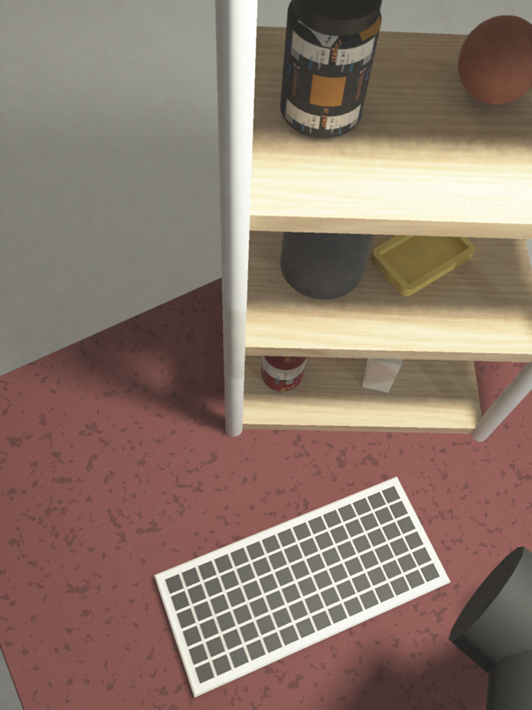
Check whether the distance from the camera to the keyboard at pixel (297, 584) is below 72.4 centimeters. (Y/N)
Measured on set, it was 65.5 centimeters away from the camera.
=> Y
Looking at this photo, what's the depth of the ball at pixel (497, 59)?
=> 43.1 centimeters.
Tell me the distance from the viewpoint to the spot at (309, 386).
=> Depth: 74.6 centimeters.
